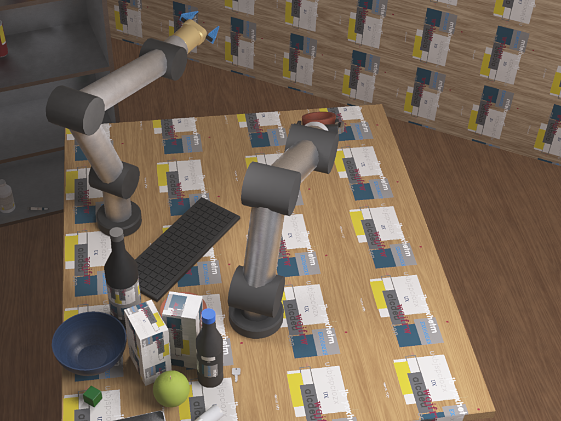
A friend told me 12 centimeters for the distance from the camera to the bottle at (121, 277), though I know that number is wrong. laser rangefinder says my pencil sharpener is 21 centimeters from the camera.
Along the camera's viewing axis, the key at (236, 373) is 219 centimeters out.
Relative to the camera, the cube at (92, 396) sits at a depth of 210 centimeters.
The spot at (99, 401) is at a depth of 212 centimeters.
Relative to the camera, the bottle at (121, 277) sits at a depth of 214 centimeters.
